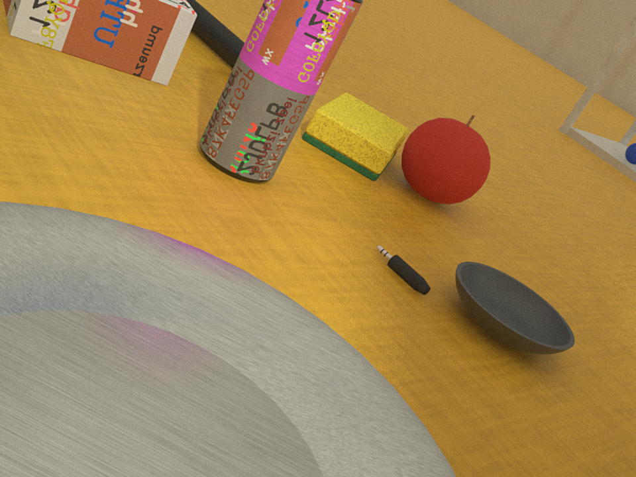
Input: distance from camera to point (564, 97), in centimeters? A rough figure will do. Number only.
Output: 200
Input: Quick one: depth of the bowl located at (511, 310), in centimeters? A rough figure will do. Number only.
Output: 50
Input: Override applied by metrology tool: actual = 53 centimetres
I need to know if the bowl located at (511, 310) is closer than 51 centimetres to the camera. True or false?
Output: False
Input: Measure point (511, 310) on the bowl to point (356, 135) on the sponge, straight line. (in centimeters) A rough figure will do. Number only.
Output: 20
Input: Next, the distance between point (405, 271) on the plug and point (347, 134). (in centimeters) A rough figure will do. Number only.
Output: 19
